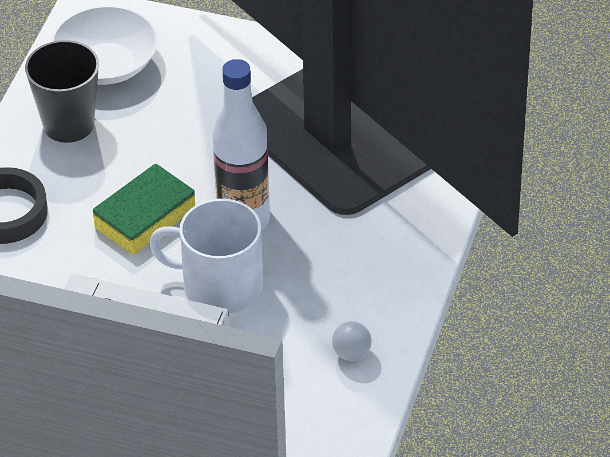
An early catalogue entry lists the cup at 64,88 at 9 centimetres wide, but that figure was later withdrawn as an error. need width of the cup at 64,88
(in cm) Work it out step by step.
Depth ≈ 295.4 cm
Endpoints: (35, 100), (97, 80)
Span in pixels = √((97 - 35)² + (100 - 80)²) = 65 px
Focal length ≈ 2570 px
True span = depth × span in pixels / focal length = 295.4 × 65 / 2570 = 7.5 cm
